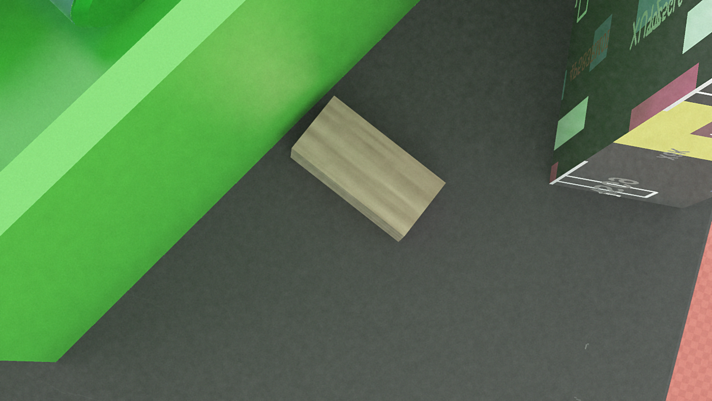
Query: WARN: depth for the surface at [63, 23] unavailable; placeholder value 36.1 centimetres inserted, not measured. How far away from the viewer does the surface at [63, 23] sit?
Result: 48.3 centimetres.
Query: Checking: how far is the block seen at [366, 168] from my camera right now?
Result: 46.6 centimetres.
